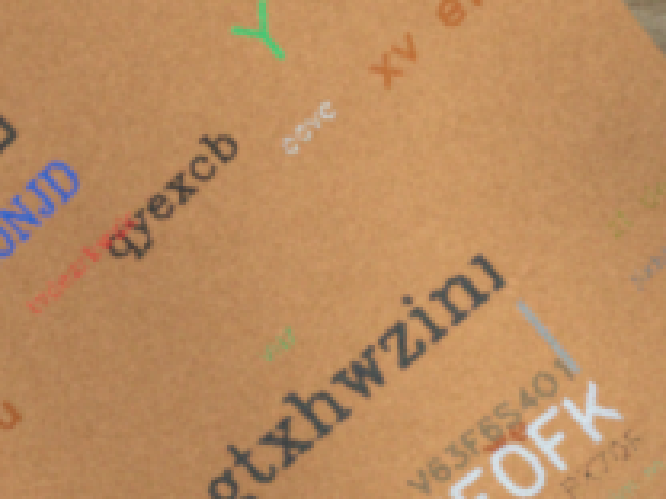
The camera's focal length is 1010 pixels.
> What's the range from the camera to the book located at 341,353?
0.162 meters
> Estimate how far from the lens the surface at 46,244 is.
0.161 meters
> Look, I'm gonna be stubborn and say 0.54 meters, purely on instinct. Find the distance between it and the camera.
0.161 meters
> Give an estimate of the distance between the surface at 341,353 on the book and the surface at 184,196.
0.035 meters
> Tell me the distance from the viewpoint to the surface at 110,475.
0.167 meters
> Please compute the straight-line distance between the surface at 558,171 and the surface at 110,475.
0.088 meters
